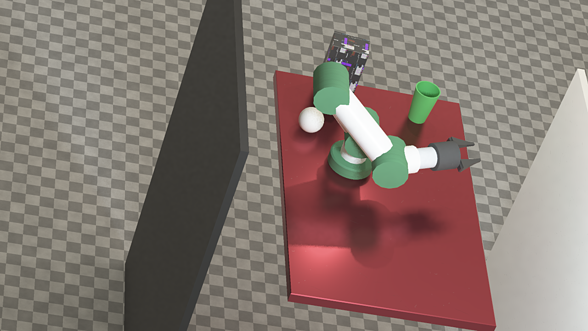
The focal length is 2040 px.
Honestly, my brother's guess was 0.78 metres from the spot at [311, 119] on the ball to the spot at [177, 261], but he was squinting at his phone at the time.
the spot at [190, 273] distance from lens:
4.91 metres
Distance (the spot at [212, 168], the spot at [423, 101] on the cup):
0.81 metres
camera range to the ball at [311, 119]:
5.31 metres
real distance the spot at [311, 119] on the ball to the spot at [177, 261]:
0.52 metres
